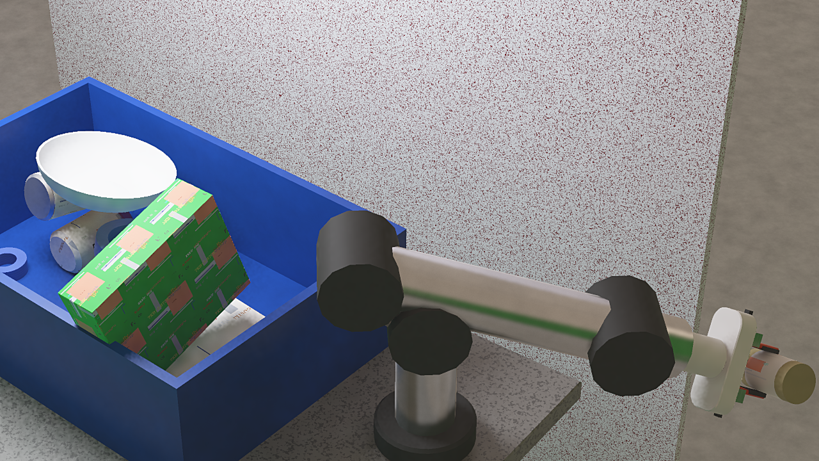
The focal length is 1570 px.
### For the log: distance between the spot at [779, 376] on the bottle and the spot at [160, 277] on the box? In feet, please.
Just about 2.4 ft.

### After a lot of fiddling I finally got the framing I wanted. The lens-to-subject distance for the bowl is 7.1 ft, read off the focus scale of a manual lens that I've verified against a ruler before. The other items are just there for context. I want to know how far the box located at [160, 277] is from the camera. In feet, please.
It's 6 ft away.

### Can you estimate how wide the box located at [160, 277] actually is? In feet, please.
0.7 ft wide.

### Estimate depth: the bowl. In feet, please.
7.1 ft, as you mentioned.

